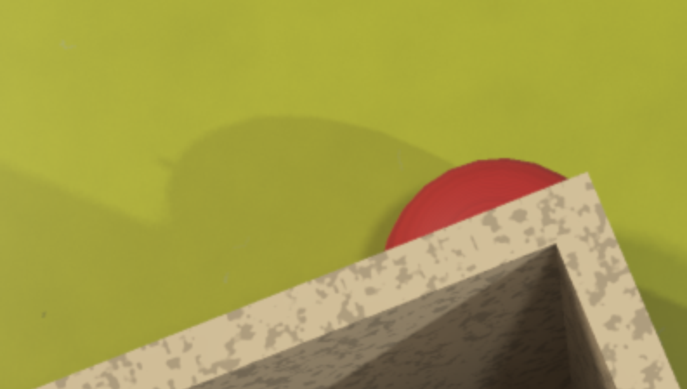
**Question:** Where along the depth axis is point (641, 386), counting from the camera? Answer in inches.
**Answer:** Looks like 14 inches.

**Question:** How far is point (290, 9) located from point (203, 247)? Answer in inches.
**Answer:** That's roughly 3 inches.

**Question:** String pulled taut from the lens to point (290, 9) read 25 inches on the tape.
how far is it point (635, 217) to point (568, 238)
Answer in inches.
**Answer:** 9 inches

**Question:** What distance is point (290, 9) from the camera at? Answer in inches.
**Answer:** It's 25 inches, as stated.

